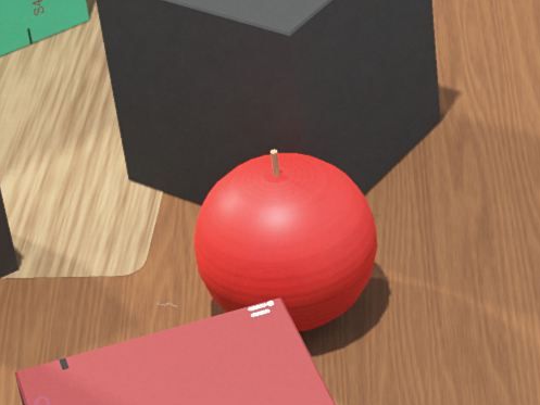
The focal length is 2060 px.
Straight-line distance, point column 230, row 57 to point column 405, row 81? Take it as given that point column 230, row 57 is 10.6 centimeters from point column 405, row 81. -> 10.6 centimeters
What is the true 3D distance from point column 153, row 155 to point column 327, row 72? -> 11.2 centimeters
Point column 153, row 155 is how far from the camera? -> 99.2 centimeters
